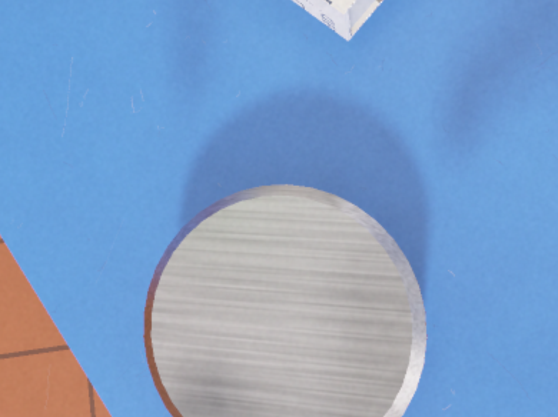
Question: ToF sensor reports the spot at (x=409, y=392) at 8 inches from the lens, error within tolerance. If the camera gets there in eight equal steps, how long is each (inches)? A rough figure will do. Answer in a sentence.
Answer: That would be 1 inch.

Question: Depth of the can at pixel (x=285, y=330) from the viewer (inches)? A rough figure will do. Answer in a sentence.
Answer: It's 8 inches away.

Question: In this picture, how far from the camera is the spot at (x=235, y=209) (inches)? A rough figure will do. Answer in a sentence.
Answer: The depth is 9 inches.

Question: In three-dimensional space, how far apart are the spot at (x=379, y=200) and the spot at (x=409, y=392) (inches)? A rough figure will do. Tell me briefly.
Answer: 3 inches

